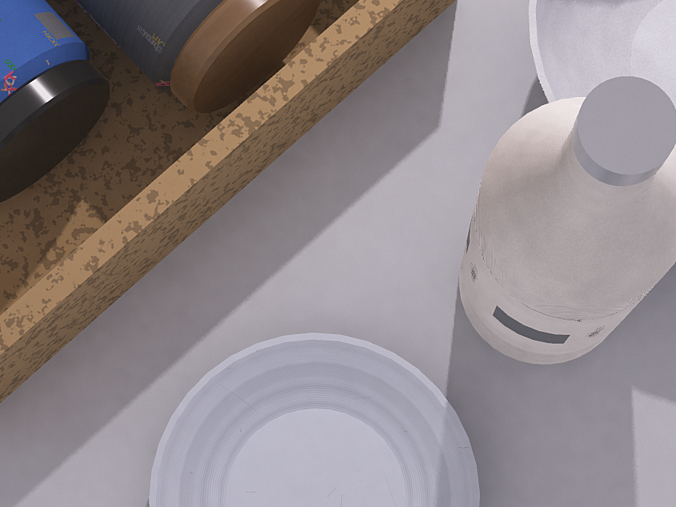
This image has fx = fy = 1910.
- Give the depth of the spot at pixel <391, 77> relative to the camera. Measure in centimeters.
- 88 cm.
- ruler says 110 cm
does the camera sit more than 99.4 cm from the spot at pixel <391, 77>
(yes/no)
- Yes.
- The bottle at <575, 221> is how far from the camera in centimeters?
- 79 cm.
